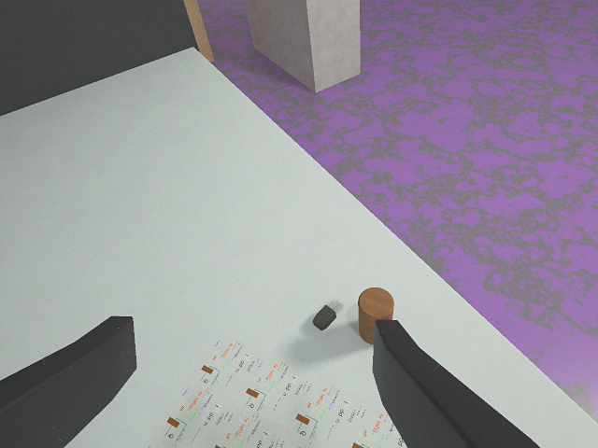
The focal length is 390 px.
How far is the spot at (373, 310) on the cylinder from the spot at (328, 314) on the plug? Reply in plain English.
The segment joining the spot at (373, 310) on the cylinder and the spot at (328, 314) on the plug has a length of 0.064 m.
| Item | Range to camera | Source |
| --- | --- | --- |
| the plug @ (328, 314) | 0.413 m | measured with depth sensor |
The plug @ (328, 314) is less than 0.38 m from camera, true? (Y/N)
N
